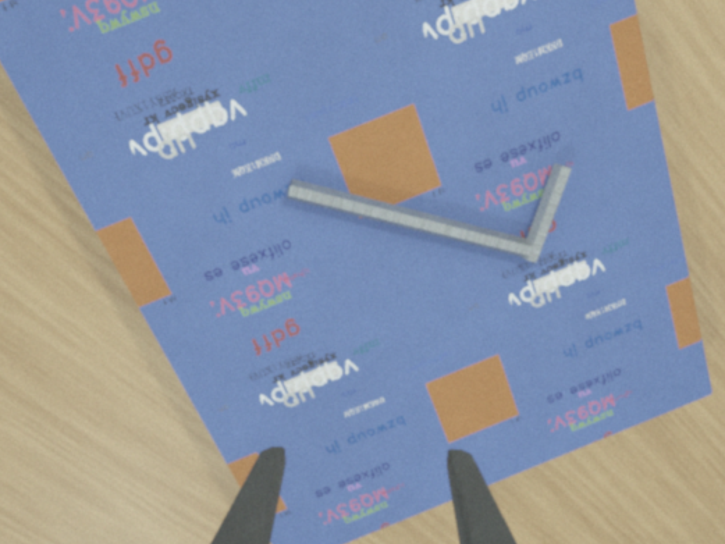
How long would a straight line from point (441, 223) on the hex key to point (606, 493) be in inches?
5.8 inches
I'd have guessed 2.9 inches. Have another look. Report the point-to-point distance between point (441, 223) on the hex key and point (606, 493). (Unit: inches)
5.8 inches
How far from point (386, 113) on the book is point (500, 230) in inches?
2 inches
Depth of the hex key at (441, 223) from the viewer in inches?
7.5 inches
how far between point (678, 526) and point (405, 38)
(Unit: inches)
9.2 inches
